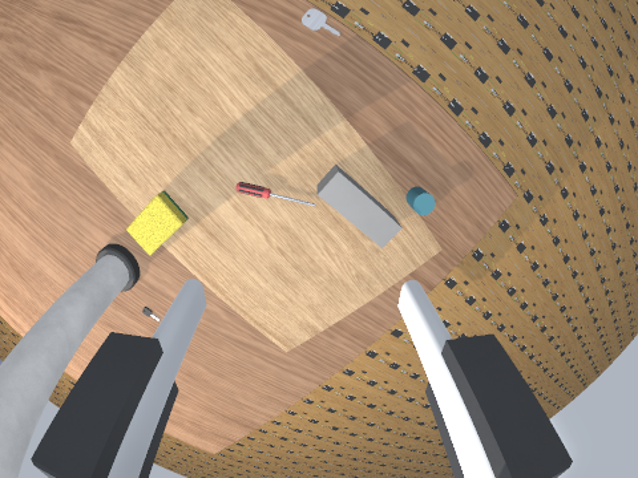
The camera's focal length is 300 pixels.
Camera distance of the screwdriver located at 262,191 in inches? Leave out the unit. 15.4
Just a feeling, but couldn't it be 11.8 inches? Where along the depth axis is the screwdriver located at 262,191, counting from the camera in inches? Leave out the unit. 15.4
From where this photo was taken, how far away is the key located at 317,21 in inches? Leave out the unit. 12.1
